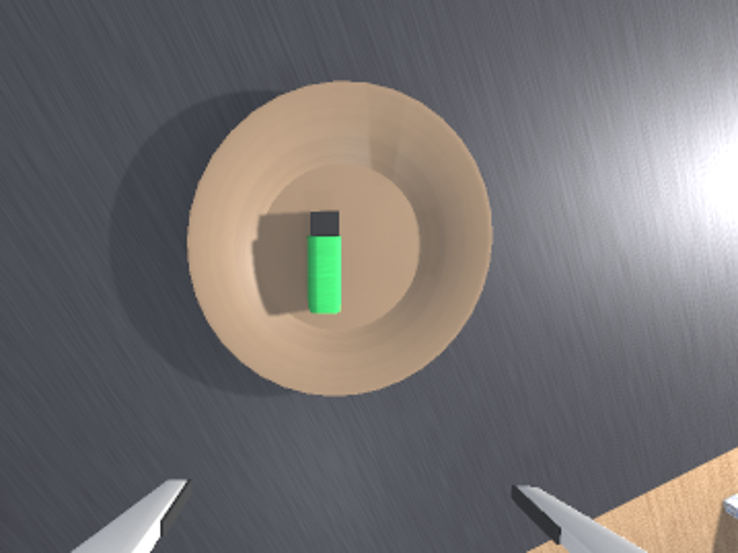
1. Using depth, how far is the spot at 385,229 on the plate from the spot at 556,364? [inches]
Around 6.1in.
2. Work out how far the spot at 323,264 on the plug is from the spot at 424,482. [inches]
Around 6.9in.
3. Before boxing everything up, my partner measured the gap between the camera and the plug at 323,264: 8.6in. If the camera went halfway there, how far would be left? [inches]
4.3in.
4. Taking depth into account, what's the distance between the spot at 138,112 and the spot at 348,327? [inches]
Around 6.3in.
